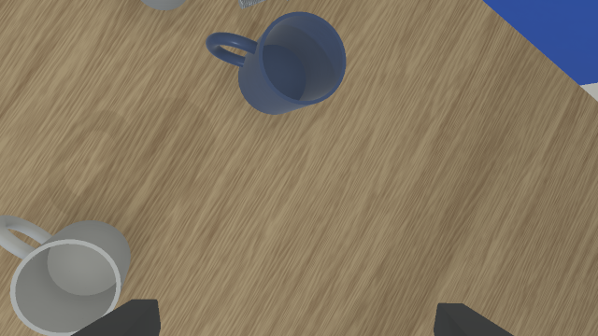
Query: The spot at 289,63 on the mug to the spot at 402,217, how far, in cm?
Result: 20.5
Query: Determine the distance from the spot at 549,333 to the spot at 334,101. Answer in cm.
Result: 41.1
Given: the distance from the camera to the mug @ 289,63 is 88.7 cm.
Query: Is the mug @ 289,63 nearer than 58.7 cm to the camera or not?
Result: No.
